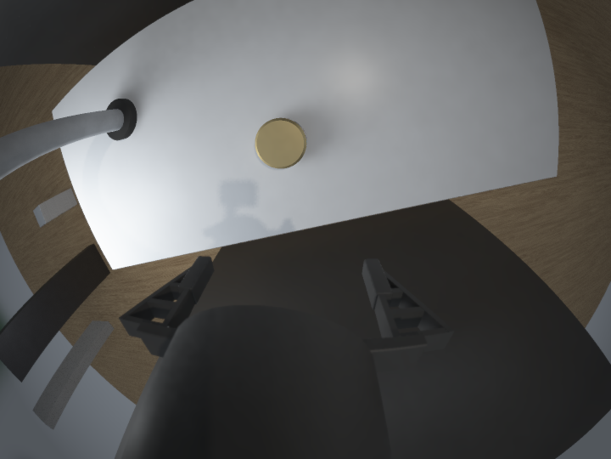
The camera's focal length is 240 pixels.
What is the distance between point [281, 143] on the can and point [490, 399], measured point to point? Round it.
around 66 centimetres

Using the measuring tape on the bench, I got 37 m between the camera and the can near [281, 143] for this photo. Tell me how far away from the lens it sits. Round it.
I think there's been a mix-up: it looks like 37 centimetres, not 37 m.

